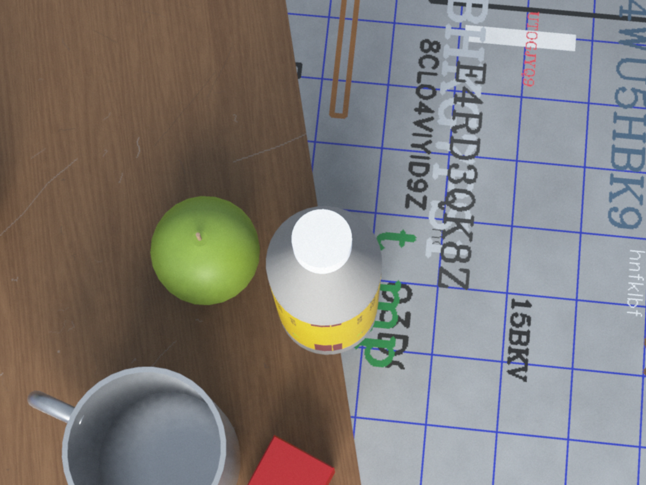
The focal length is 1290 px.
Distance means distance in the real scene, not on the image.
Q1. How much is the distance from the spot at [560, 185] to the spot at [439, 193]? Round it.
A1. 0.08 metres

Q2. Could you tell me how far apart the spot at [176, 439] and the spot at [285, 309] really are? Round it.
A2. 0.14 metres

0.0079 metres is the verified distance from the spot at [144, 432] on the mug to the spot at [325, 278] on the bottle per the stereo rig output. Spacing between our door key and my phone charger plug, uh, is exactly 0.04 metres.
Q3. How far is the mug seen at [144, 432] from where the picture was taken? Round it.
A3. 0.8 metres

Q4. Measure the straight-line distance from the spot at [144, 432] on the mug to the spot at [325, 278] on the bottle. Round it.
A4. About 0.2 metres, going by the photo. Is 0.0079 metres a typo?

